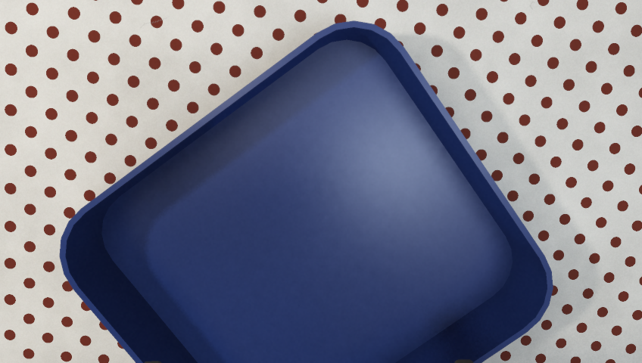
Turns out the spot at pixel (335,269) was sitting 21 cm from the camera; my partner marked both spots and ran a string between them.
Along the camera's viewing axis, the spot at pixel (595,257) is 21 cm out.
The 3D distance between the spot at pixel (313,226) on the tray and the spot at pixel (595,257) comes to 12 cm.
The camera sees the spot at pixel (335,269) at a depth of 21 cm.
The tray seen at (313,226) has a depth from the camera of 21 cm.
